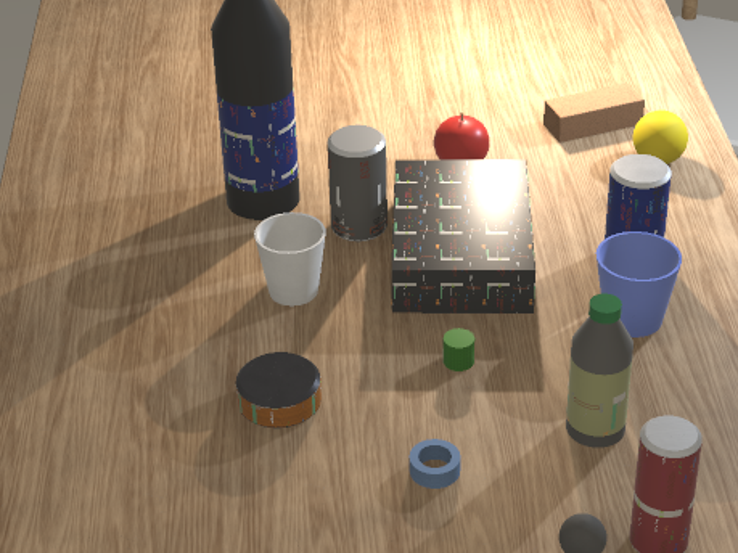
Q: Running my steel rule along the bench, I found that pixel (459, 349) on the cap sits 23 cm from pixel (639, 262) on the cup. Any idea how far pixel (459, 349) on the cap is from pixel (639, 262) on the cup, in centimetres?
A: 23
